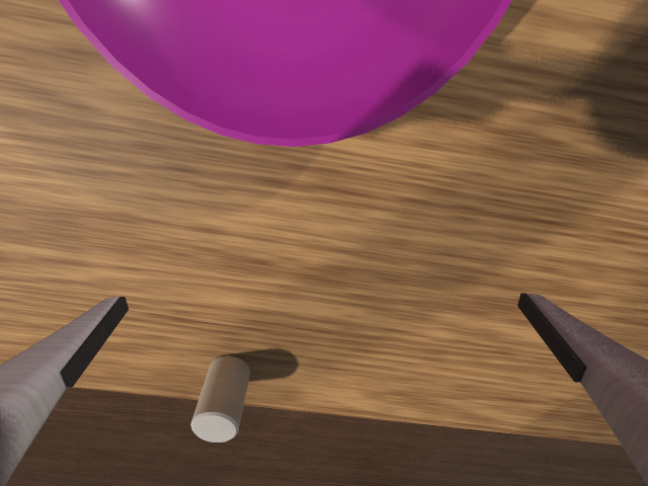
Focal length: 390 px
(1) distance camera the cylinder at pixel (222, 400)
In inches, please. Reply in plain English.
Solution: 8.9 in, roughly.
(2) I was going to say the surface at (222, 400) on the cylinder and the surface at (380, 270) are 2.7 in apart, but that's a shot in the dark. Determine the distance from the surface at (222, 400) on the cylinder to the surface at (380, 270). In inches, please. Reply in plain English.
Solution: Estimated: 4.7 in.
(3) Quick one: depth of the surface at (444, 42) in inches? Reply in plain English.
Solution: About 5.6 in.
